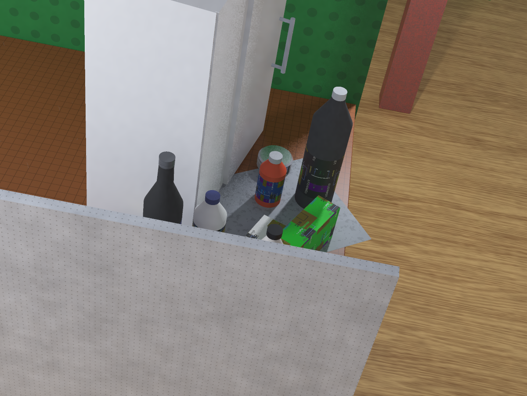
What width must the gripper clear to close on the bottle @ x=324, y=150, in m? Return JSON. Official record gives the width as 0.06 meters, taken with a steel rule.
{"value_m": 0.06}
